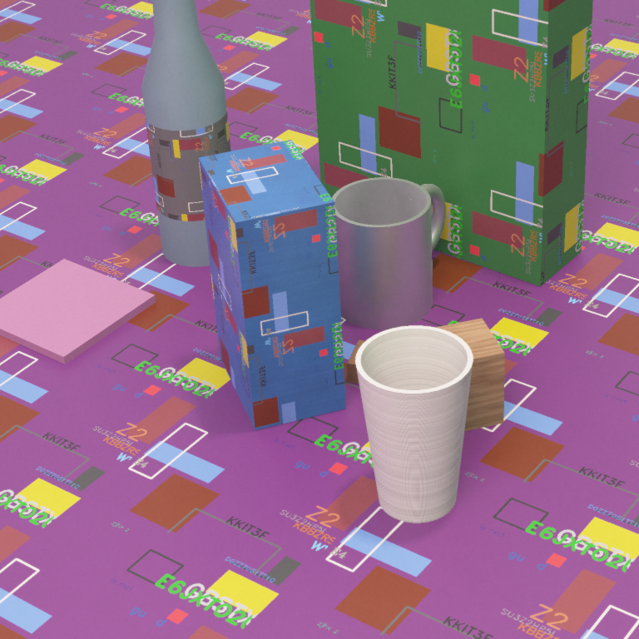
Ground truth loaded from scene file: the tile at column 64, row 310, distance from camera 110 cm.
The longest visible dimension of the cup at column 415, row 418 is 11.3 cm.
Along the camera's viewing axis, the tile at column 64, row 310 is 110 cm out.
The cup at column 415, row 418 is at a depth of 85.4 cm.
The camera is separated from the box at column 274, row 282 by 93.1 cm.
